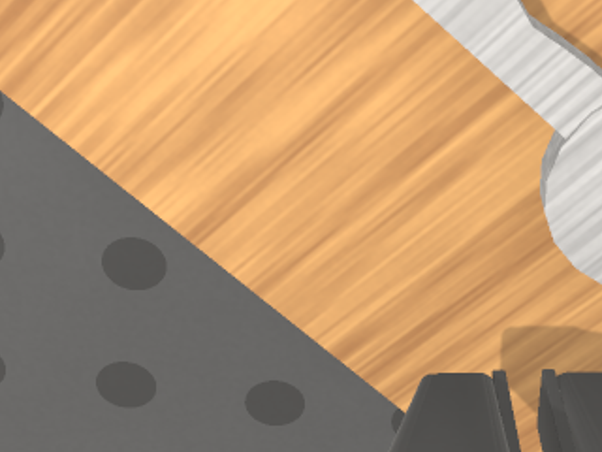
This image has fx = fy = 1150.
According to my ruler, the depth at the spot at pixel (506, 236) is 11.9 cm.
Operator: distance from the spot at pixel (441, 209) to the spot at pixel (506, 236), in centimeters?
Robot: Straight line: 0.8 cm.
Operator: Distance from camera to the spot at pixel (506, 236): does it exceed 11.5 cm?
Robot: Yes
